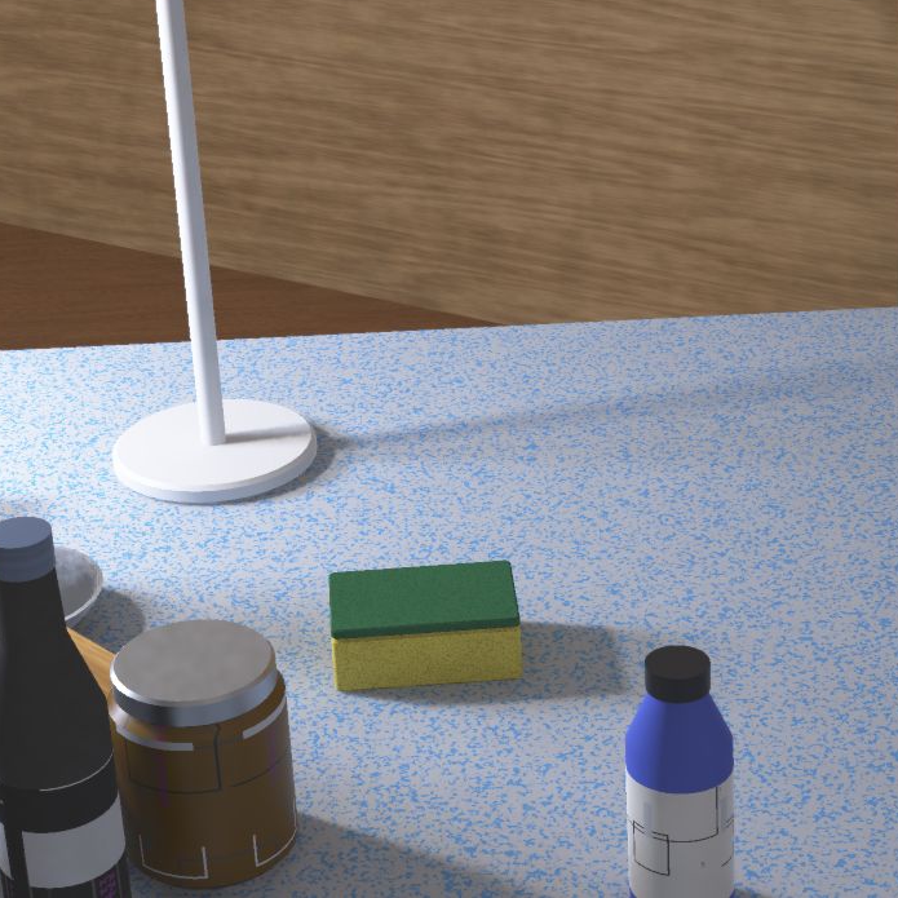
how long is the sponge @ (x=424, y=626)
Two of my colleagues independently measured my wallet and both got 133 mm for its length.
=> Around 104 mm, longest side.
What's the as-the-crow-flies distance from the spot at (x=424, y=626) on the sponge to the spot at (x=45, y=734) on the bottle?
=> They're about 324 mm apart.
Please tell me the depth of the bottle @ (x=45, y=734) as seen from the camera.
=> 1146 mm.
